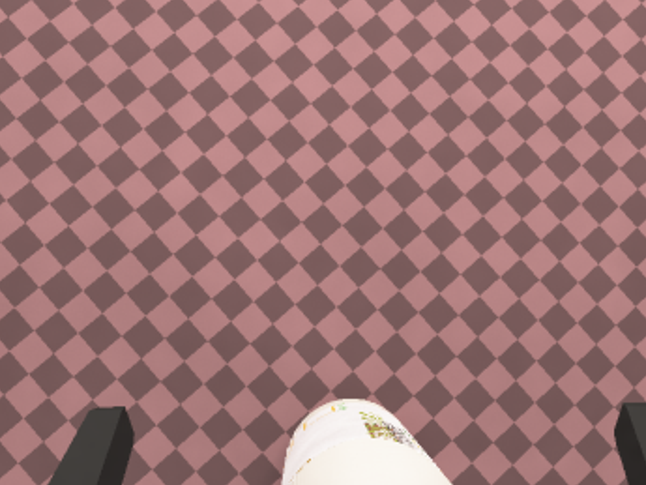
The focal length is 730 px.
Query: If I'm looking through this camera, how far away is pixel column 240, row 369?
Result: roughly 324 millimetres
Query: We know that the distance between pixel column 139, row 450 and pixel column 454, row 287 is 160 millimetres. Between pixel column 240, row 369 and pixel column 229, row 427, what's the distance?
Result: roughly 26 millimetres
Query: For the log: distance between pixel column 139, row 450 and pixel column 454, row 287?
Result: 160 millimetres
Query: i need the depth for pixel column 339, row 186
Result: roughly 344 millimetres
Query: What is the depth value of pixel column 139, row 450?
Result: roughly 331 millimetres
